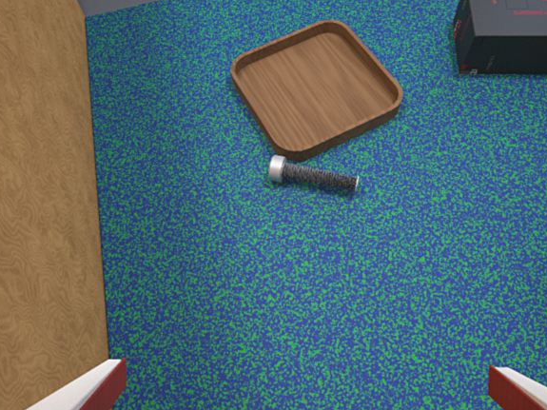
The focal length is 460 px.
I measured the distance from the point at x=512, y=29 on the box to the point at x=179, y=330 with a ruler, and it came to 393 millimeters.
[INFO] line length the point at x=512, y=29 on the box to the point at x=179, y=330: 393 millimeters
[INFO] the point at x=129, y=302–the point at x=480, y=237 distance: 293 millimeters
